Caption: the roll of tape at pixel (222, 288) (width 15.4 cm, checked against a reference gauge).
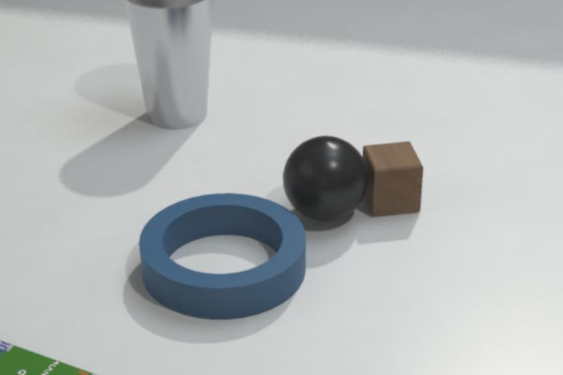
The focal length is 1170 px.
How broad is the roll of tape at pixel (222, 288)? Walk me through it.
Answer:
Real size = 15.4 cm (from the question)
There's nothing to calculate: the width is 15.4 cm.
